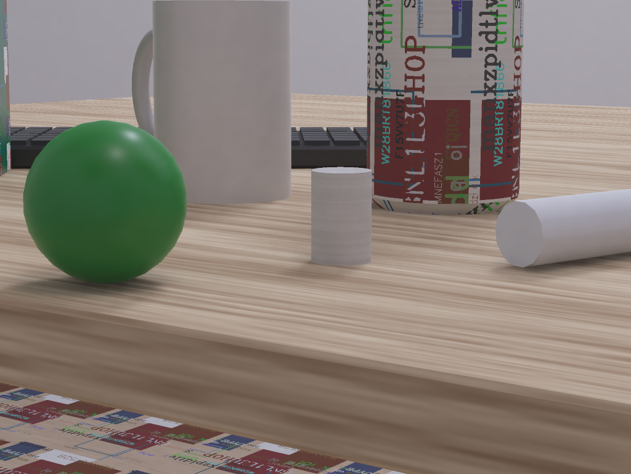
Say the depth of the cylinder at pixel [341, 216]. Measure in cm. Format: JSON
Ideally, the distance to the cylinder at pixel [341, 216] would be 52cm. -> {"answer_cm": 52.4}
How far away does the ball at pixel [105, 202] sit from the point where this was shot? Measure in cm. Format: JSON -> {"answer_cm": 46}
